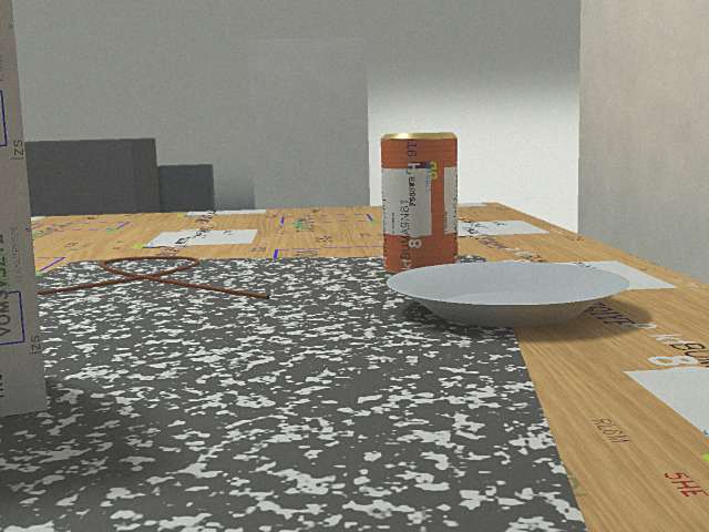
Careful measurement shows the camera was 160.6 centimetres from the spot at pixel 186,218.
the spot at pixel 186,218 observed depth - 160.6 centimetres
